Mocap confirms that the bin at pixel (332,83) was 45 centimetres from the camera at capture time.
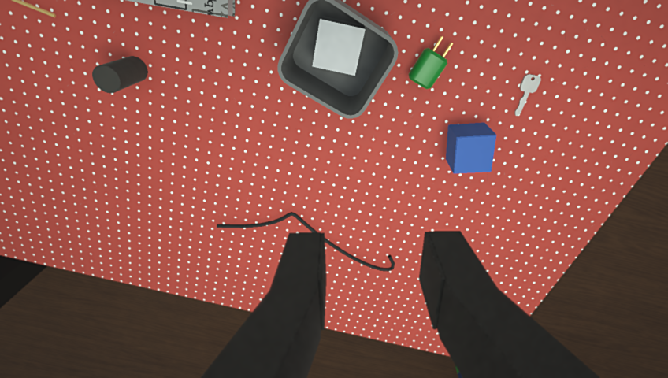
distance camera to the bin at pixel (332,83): 45 centimetres
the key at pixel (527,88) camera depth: 44 centimetres
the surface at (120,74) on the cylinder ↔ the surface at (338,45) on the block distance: 25.1 centimetres
